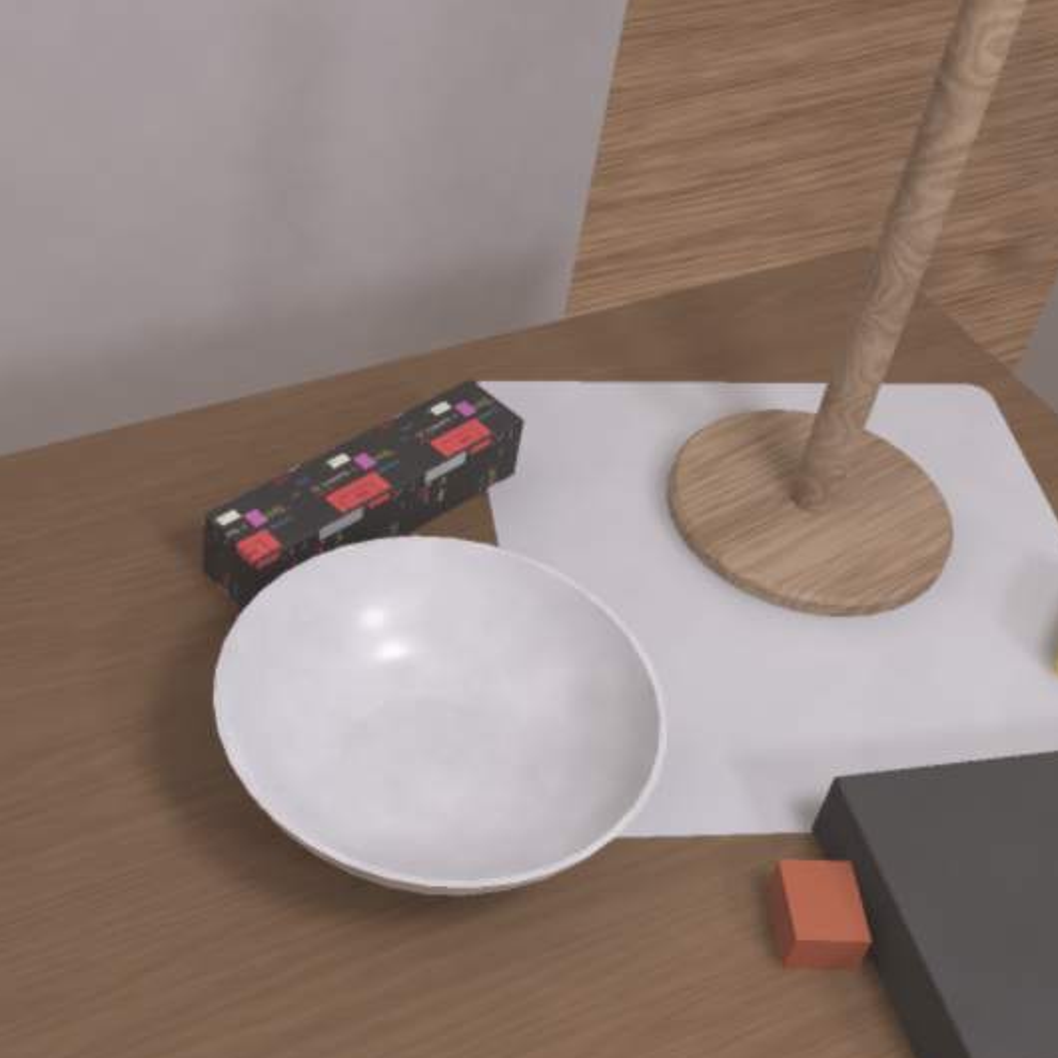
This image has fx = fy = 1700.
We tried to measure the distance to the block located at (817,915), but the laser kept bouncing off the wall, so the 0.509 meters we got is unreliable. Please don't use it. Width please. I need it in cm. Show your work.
Distance: about 68.6 cm
Edge pixels: (773, 923), (861, 904)
Size in pixels = sqrt((861 - 773)^2 + (923 - 904)^2) = 90 px
Real size = distance * size in pixels / focal length = 68.6 * 90 / 1700 = 3.6 cm
